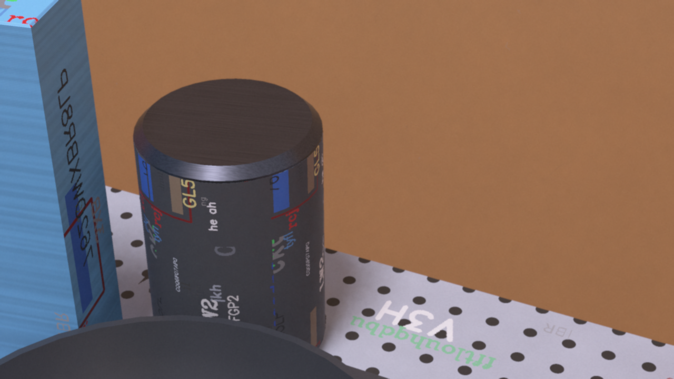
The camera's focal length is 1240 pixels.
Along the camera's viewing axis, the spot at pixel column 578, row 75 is 73 centimetres out.
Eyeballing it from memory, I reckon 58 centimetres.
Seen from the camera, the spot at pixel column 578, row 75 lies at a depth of 73 centimetres.
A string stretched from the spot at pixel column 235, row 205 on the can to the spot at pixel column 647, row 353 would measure 20 centimetres.
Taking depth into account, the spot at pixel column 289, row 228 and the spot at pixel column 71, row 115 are 9 centimetres apart.
